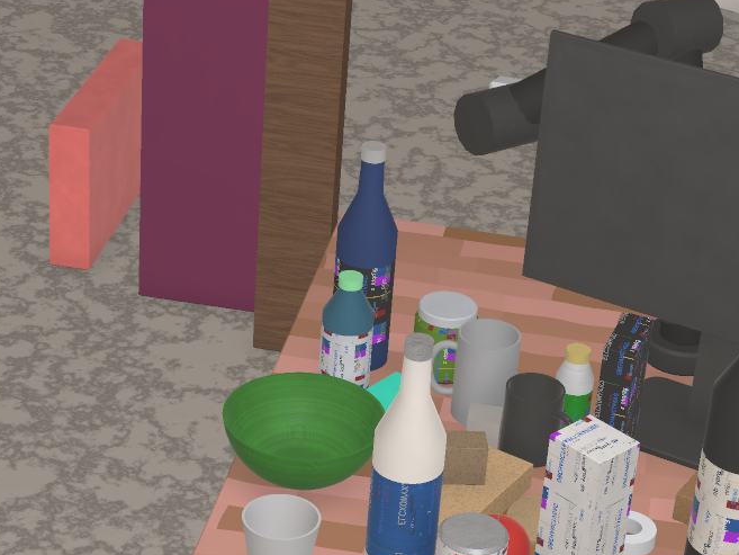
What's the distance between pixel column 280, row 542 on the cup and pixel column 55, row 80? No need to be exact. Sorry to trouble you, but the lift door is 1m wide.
3m
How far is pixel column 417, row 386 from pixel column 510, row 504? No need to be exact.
0.3m
